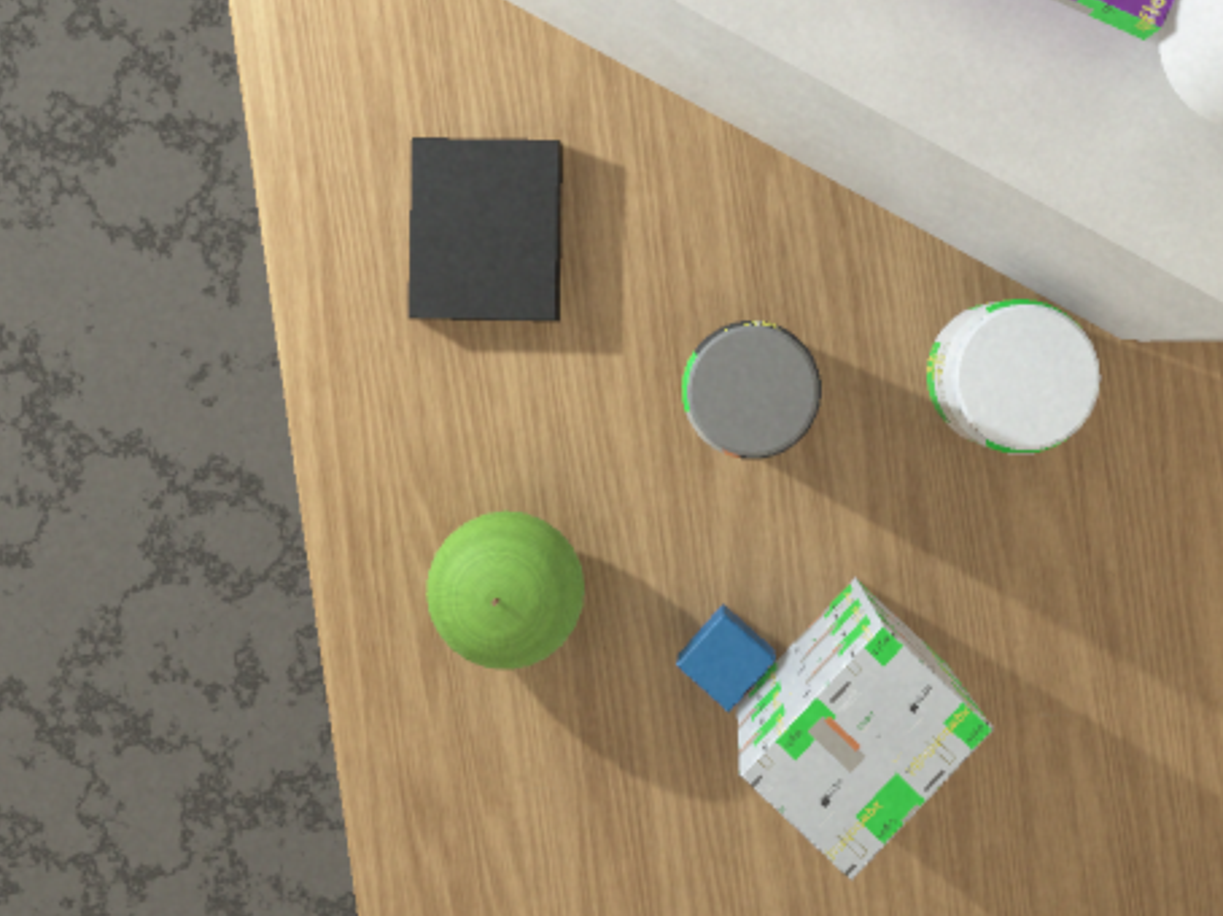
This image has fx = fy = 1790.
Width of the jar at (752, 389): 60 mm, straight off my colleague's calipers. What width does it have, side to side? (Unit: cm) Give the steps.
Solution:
True size ≈ 6.0 cm (your figure)
Answer: 6.0 cm
